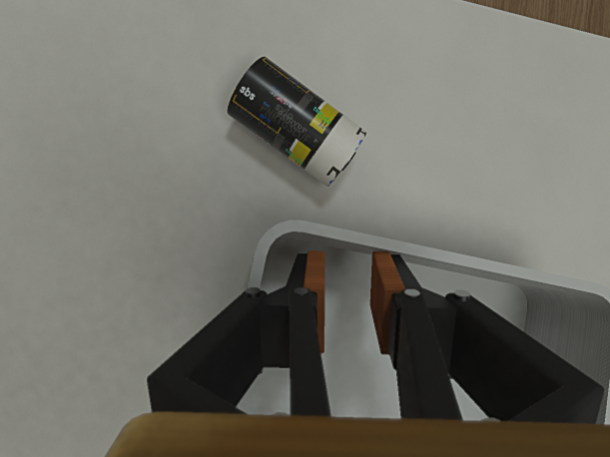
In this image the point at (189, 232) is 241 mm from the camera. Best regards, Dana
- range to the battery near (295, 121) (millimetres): 214
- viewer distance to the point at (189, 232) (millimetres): 241
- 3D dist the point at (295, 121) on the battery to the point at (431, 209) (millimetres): 113
